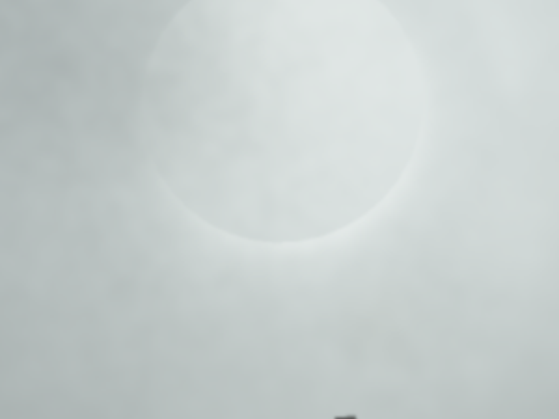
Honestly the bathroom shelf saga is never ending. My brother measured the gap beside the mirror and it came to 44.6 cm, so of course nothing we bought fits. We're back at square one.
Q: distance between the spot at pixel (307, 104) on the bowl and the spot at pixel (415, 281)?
About 4.8 cm.

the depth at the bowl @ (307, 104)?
About 19 cm.

